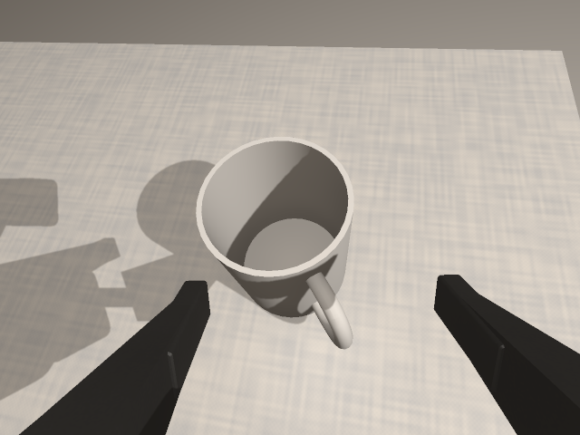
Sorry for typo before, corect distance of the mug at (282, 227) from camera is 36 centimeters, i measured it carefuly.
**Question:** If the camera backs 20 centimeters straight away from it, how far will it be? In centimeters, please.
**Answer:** 56

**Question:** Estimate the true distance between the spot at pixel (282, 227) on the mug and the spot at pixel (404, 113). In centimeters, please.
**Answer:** 21

